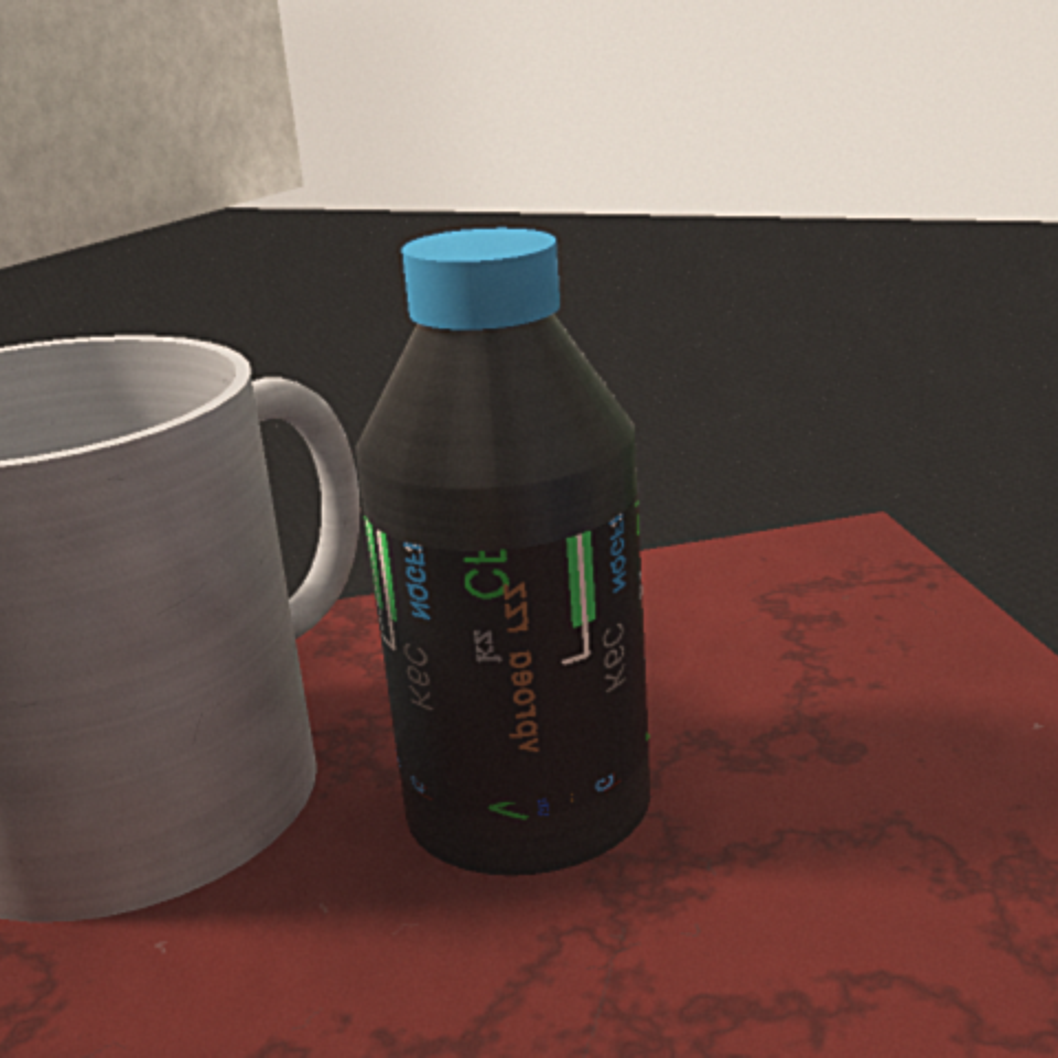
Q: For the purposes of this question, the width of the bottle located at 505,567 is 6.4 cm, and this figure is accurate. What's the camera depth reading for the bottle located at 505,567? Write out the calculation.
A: Physical span: about 6.4 cm (as stated)
Edges: (372, 559), (638, 544)
Apparent span = sqrt((638 - 372)^2 + (559 - 544)^2) = 266 px
Focal length: about 1320 px
Depth = focal length * physical span / apparent span = 1320 * 6.4 / 266 = 31.8 cm
